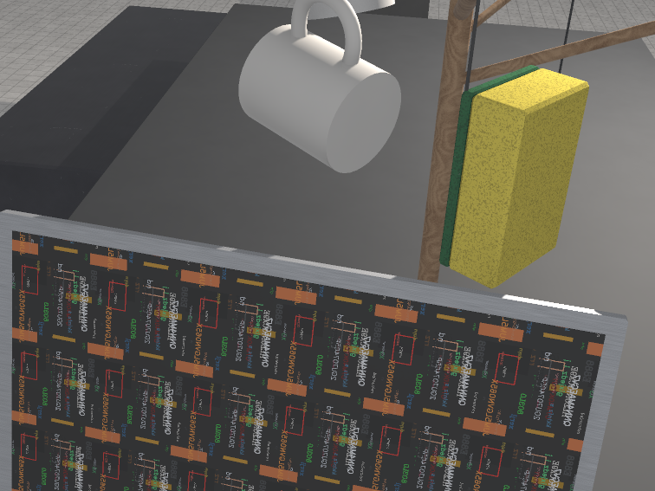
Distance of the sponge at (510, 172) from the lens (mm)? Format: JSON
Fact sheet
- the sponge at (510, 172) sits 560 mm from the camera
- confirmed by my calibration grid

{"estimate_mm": 560}

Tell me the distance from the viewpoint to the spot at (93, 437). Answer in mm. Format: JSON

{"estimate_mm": 651}

